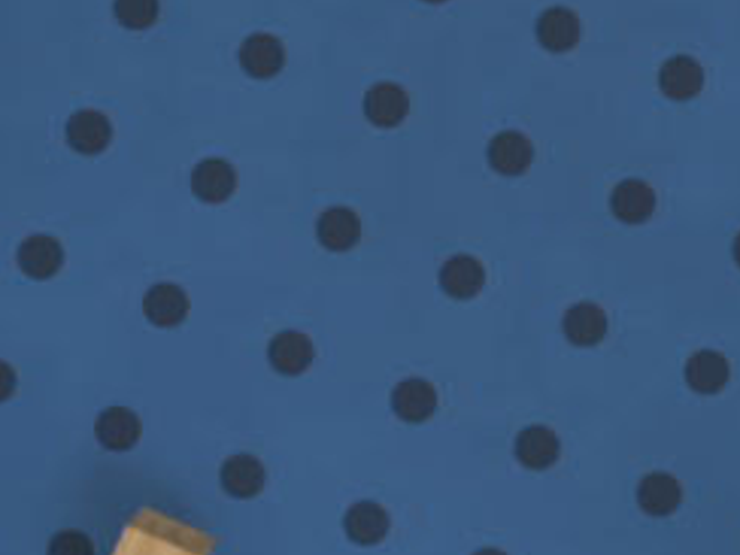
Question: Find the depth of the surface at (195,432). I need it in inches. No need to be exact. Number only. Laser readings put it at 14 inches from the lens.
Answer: 14

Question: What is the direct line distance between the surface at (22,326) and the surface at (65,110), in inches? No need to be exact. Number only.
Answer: 2

